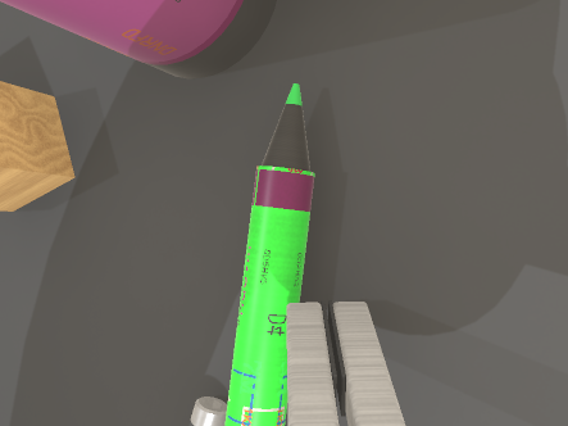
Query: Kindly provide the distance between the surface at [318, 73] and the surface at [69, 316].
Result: 11 cm.
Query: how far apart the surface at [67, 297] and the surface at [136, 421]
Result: 4.5 cm.
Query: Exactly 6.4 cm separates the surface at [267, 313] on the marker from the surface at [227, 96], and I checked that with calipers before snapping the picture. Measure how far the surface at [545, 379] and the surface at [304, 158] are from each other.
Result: 7.5 cm.
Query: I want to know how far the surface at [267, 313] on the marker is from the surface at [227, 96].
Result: 6.4 cm.
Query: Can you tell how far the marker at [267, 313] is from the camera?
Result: 14.2 cm.
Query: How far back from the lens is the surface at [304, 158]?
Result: 14.6 cm.
